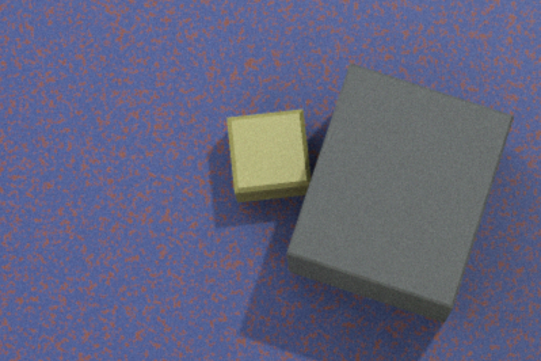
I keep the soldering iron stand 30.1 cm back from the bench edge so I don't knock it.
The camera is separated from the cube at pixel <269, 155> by 68.8 cm.
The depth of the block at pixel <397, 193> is 65.7 cm.
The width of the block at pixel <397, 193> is 5.1 cm.
